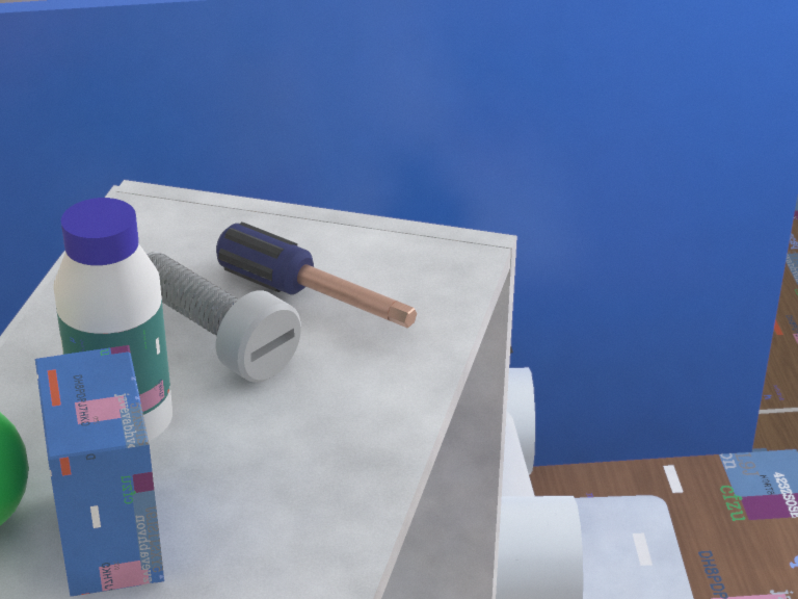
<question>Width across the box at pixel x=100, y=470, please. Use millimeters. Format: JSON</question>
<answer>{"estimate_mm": 37}</answer>
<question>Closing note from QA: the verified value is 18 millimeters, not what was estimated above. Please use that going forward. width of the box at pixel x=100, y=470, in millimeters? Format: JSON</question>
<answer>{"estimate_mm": 18}</answer>
